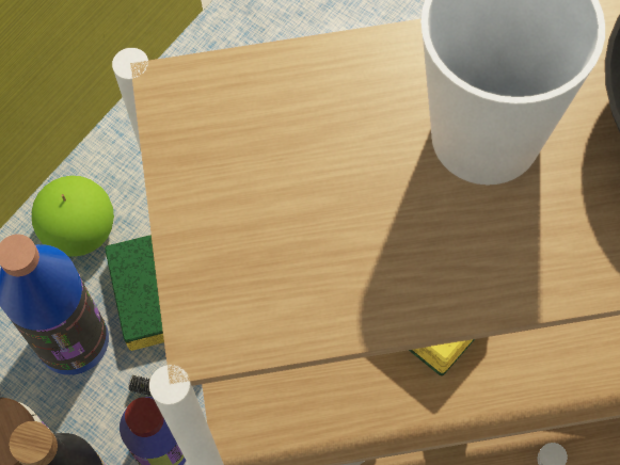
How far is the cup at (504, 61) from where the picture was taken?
24.2 inches
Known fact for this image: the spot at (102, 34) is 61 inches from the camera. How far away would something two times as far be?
122 inches
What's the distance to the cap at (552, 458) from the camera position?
40 inches
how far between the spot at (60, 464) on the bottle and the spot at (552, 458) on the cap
16.7 inches
